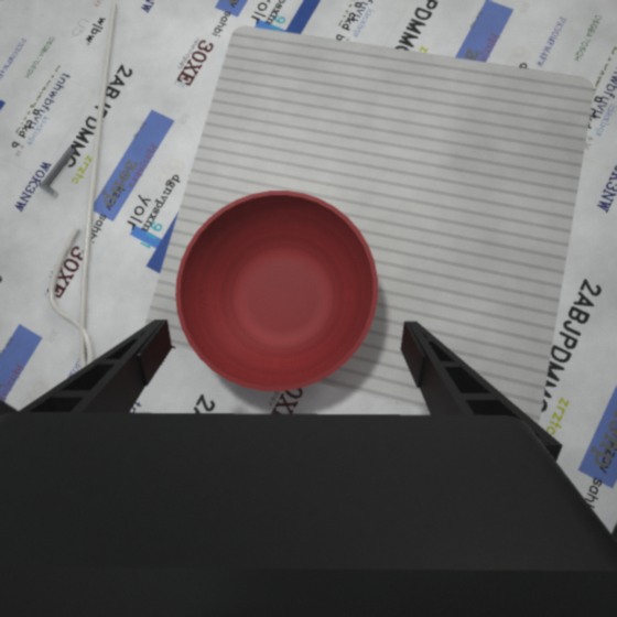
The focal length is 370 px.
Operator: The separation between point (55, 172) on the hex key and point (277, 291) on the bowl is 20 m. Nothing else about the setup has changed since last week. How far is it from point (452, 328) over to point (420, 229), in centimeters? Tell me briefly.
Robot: Estimated: 7.4 cm.
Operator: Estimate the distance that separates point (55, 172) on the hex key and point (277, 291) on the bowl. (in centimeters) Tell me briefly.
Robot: 20 m can't be right. It looks like about 20.4 cm.
